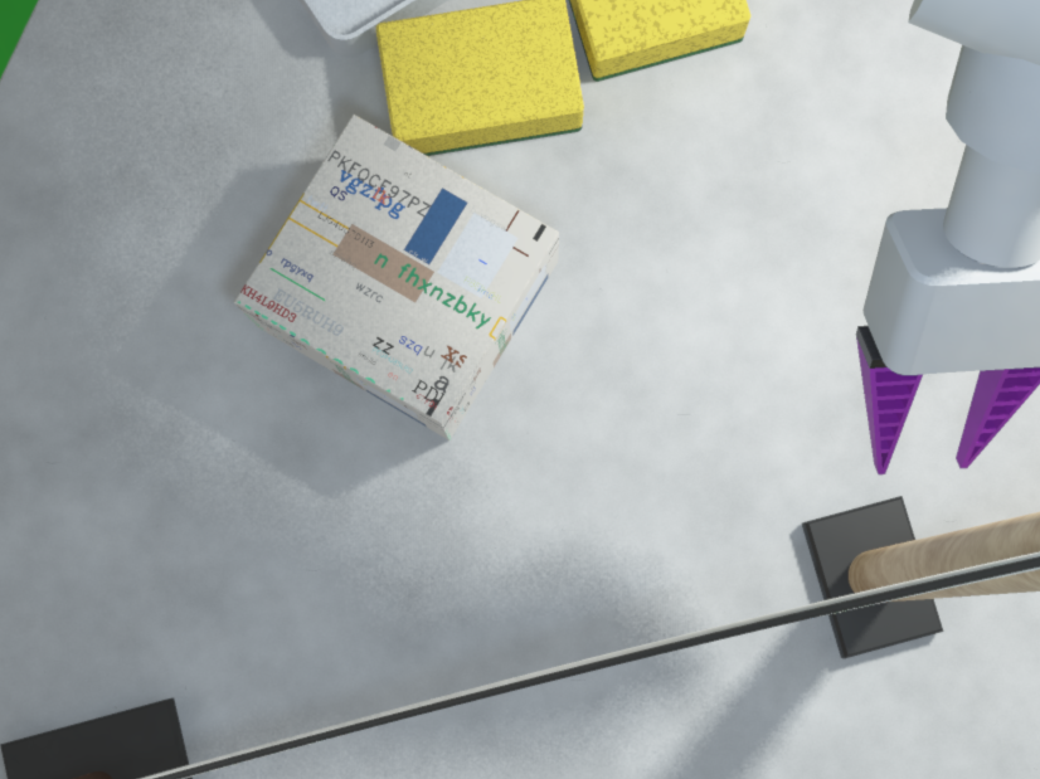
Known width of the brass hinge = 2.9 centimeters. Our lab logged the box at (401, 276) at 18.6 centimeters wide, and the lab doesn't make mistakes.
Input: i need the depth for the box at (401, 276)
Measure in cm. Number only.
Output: 110.1
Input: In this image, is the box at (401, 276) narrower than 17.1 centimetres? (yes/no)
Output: No
